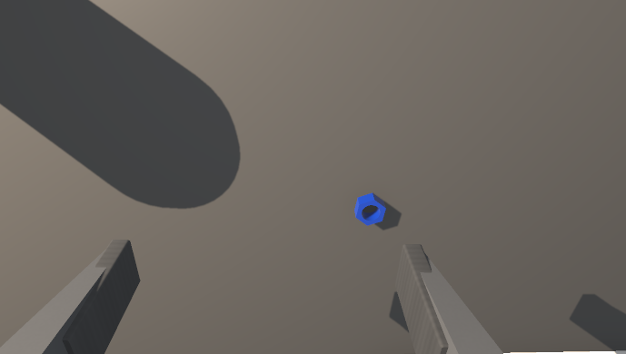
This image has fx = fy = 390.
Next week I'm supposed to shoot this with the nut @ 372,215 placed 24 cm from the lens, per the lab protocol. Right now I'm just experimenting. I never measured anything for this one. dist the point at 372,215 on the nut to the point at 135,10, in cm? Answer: 16.9 centimeters
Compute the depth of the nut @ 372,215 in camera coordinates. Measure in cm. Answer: 23.7 centimeters
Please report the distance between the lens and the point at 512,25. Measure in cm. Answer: 19.1 centimeters
